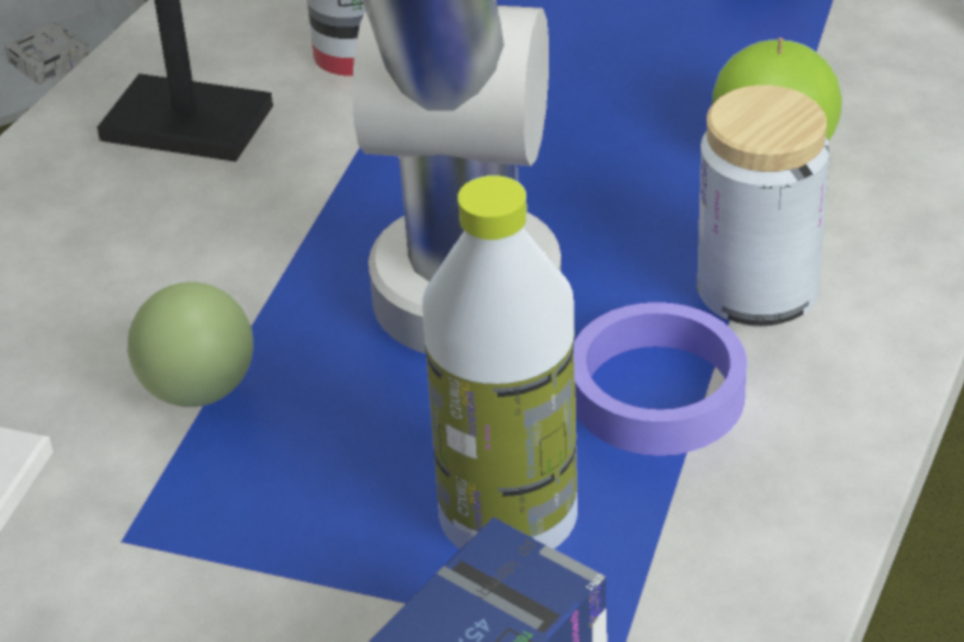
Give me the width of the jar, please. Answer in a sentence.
The width of the jar is 0.07m.
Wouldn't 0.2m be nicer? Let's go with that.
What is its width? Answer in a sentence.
In reality, the jar is 0.07m wide.
